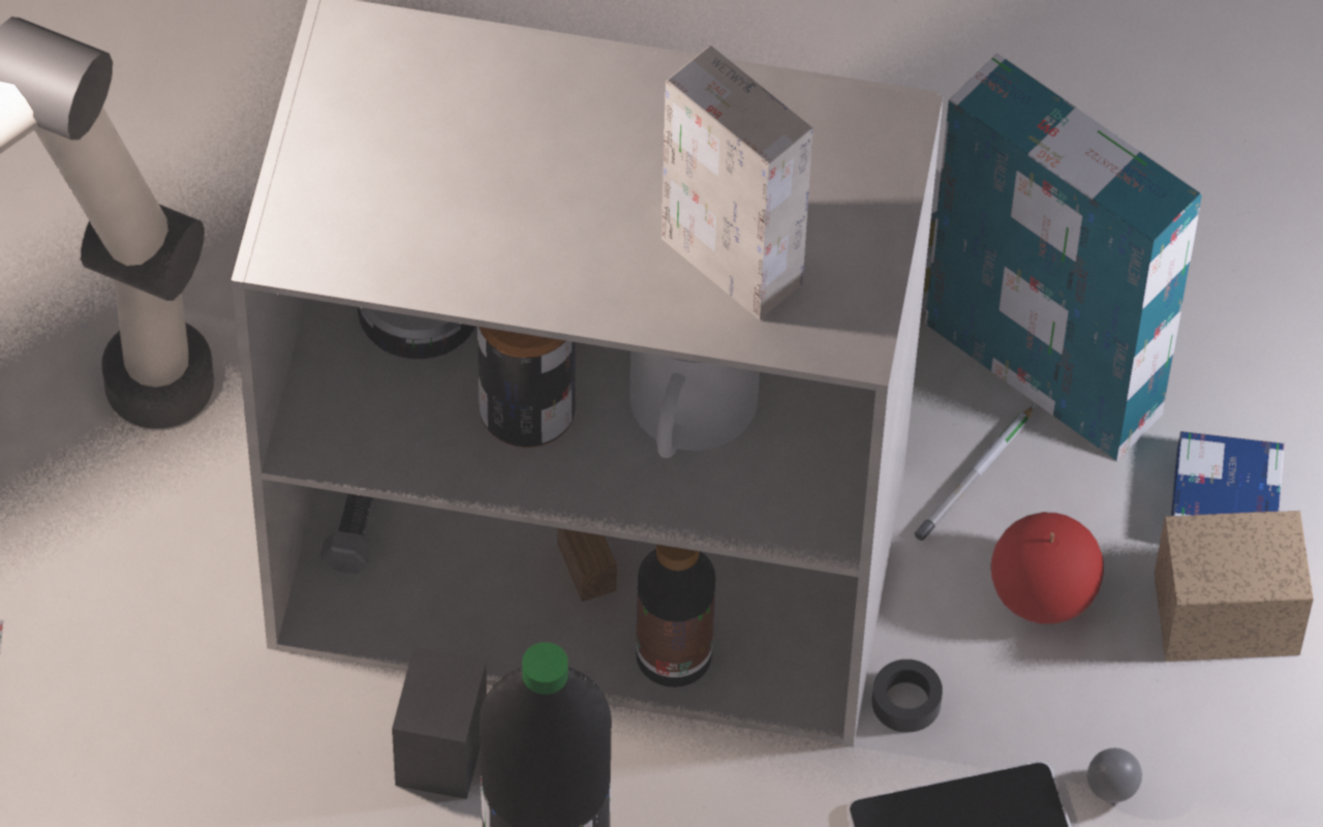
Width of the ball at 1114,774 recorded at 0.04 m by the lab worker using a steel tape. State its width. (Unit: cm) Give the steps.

True size = 4.0 cm (your figure)
No estimate is needed, so the answer is 4.0 cm.
